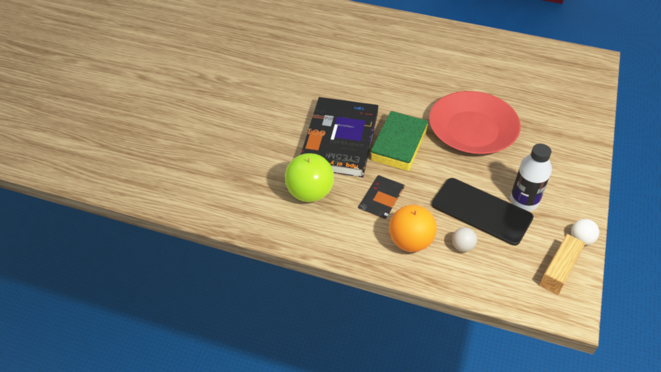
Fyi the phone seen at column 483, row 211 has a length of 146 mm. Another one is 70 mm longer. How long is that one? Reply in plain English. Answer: It works out to 216 mm.
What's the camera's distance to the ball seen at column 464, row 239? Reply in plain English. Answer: The range from the camera to the ball seen at column 464, row 239 is 969 mm.
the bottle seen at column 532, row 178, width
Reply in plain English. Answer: The bottle seen at column 532, row 178 has a width of 45 mm.
